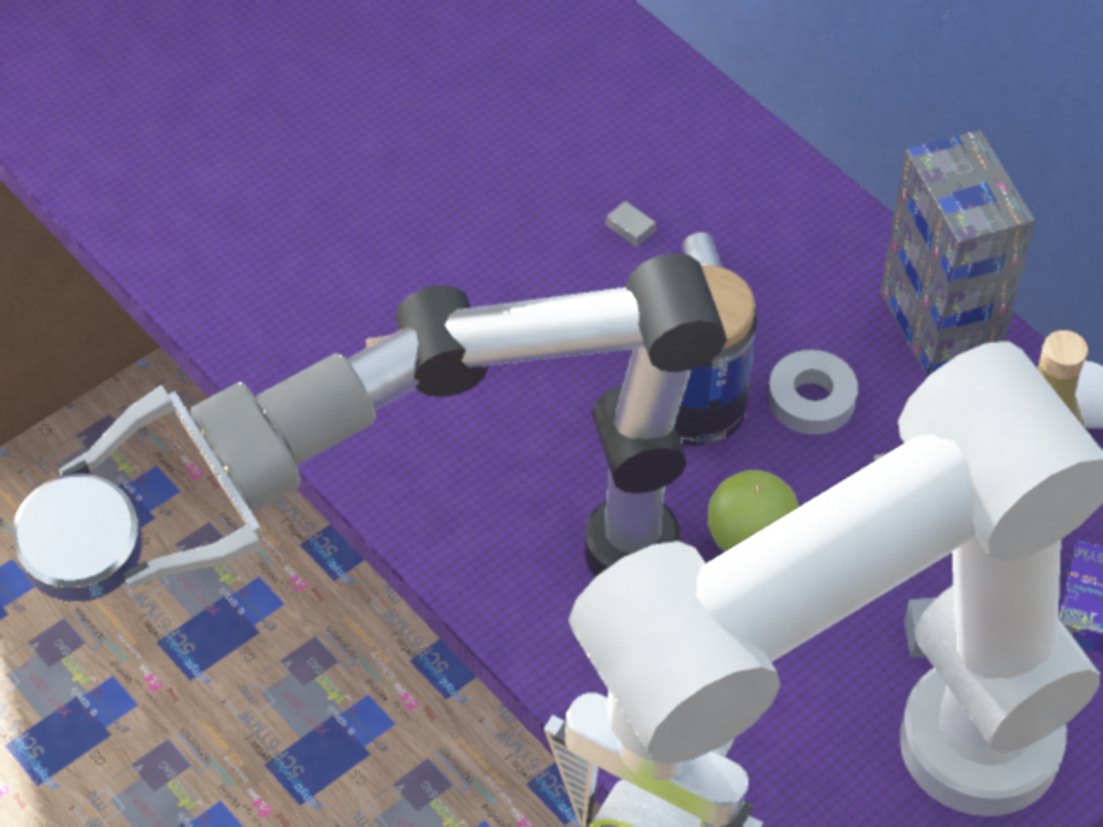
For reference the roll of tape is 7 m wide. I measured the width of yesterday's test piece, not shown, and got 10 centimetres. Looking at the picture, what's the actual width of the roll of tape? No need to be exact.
That 7 m doesn't fit this picture. I'd estimate 7 centimetres.

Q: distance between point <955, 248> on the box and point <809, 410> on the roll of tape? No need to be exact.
Approx. 18 centimetres

